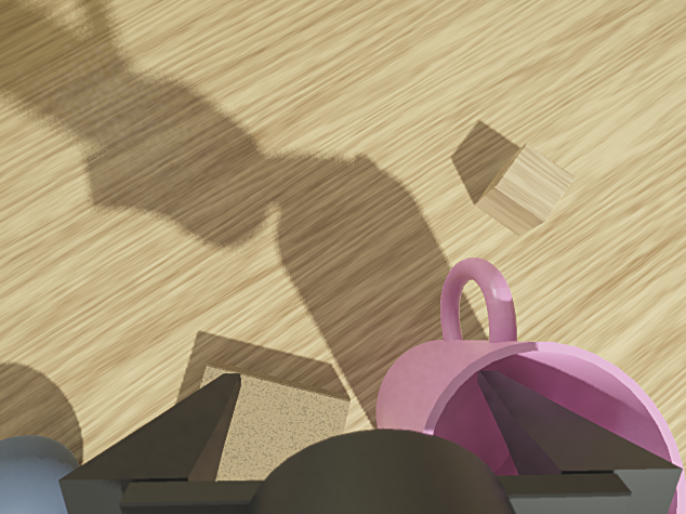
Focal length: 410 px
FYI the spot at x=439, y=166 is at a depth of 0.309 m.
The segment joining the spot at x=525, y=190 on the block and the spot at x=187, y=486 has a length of 0.247 m.
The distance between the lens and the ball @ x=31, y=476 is 0.214 m.
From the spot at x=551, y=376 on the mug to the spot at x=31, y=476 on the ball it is 0.273 m.
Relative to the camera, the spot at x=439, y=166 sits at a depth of 0.309 m.
